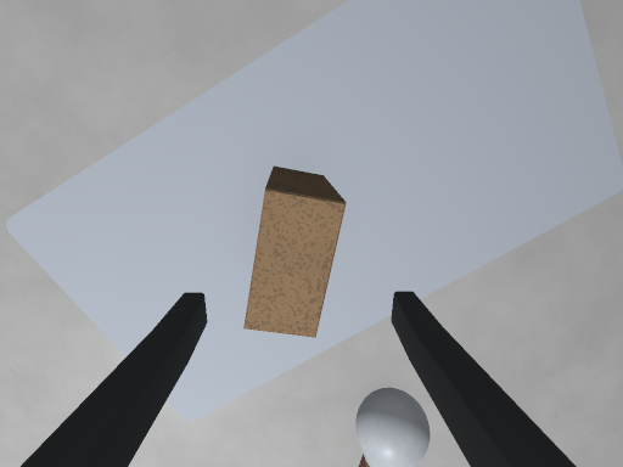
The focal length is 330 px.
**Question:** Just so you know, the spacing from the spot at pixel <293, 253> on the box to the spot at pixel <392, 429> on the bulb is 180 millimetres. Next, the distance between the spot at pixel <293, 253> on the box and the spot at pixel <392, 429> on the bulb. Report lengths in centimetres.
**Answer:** 18cm

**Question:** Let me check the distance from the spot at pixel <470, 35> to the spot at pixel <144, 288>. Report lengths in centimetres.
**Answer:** 28.8cm

